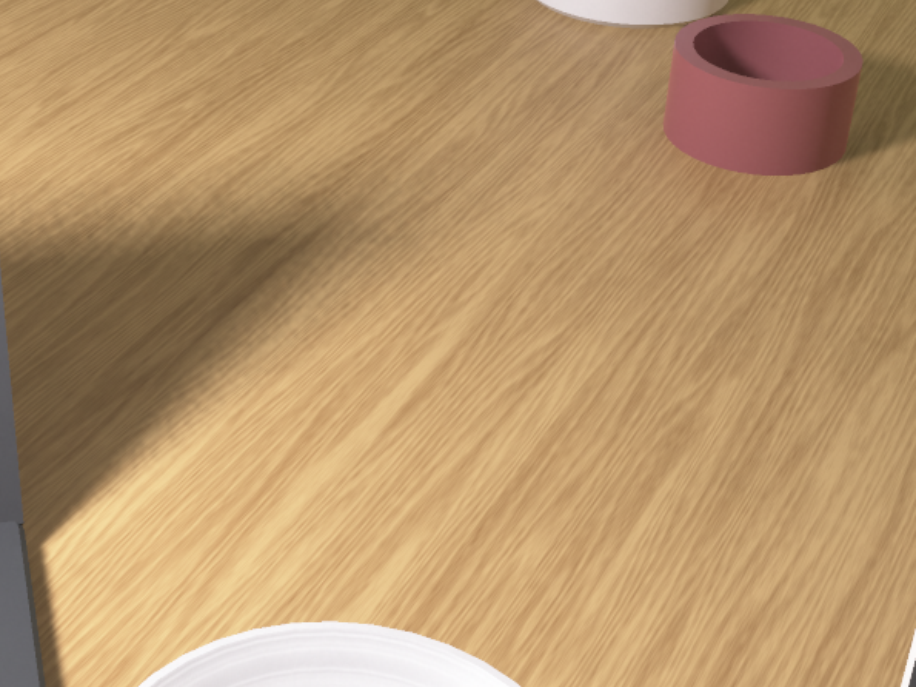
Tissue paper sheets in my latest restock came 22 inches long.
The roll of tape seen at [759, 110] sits 36 inches from the camera.
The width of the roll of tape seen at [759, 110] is 3.6 inches.
